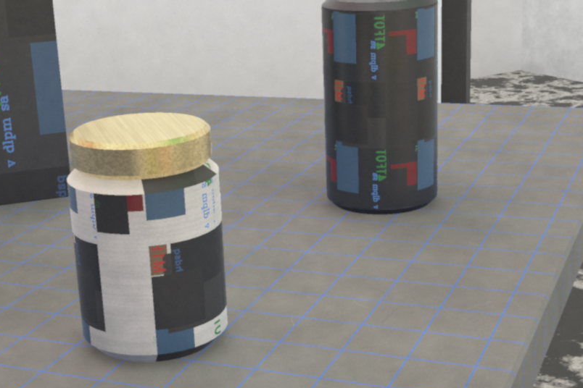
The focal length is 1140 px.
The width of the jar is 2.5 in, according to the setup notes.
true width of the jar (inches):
2.5
